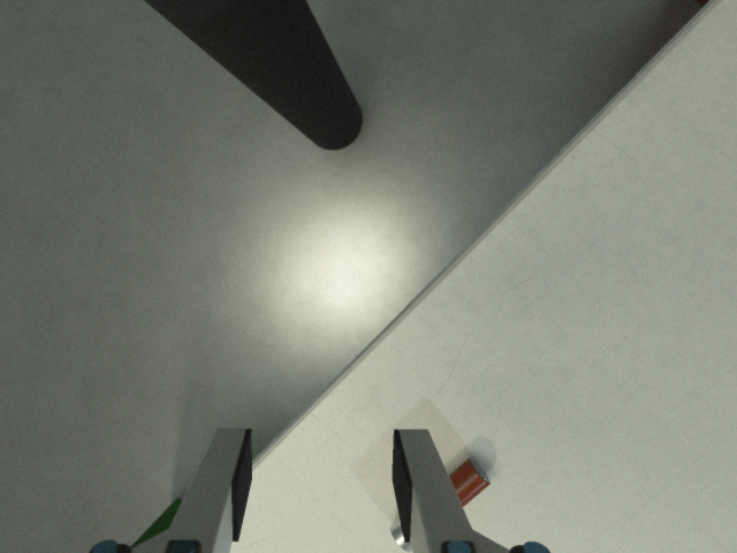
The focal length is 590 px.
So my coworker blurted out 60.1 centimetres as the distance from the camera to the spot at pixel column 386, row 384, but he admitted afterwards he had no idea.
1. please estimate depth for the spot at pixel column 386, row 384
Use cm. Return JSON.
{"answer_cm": 28.1}
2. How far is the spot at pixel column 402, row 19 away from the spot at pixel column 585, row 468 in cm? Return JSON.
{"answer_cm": 77}
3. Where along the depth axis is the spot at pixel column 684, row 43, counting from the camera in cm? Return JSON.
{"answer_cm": 25.9}
